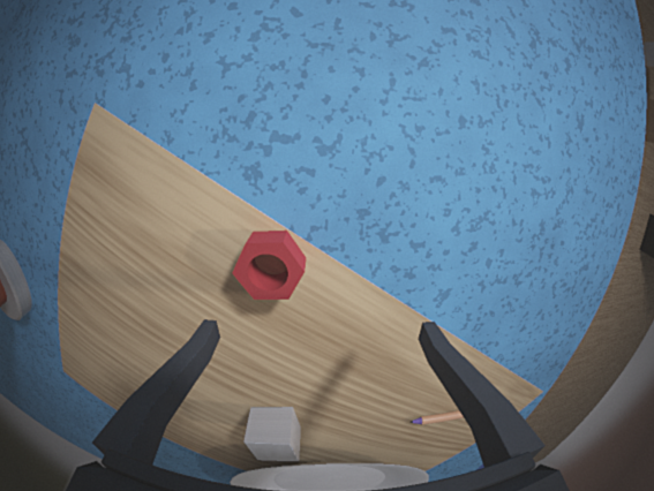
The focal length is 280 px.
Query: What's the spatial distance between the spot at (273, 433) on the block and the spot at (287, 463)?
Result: Measured point to point, the spot at (273, 433) on the block and the spot at (287, 463) are 13.9 cm apart.
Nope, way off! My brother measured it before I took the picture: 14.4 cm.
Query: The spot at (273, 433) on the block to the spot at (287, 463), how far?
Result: The spot at (273, 433) on the block and the spot at (287, 463) are 14.4 cm apart.
